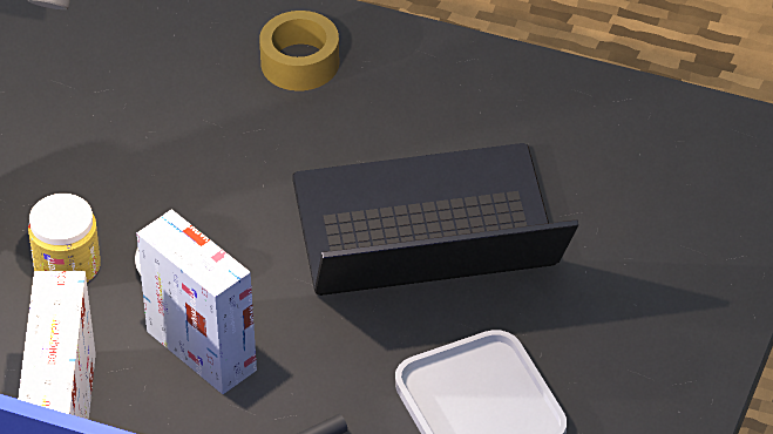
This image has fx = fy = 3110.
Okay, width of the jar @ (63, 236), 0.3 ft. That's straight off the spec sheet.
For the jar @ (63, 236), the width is 0.3 ft.
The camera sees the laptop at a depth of 14.6 ft.
